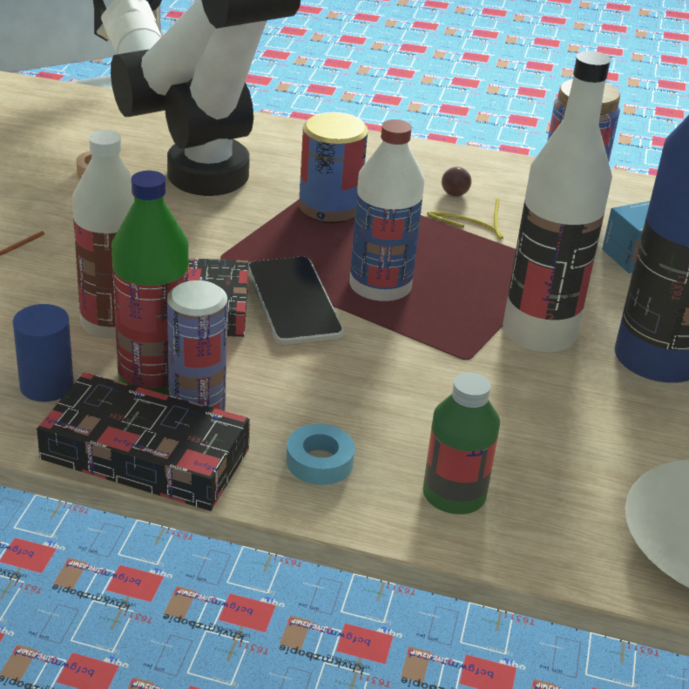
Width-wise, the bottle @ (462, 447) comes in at 5.3cm.
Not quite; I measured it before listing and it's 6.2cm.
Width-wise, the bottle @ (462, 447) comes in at 6.2cm.
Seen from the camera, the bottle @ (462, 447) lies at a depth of 118.8cm.
